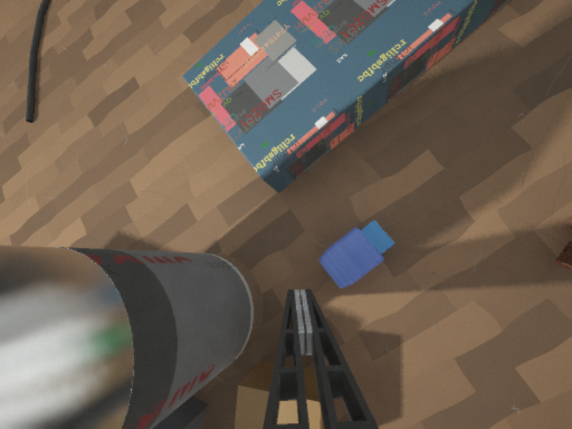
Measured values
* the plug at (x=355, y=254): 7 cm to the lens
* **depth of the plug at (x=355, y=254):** 7 cm.
